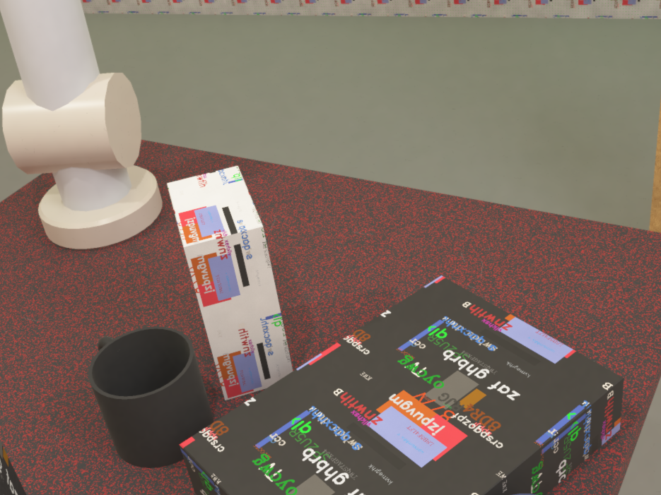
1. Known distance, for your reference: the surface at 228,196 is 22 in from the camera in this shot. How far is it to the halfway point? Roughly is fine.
11 in
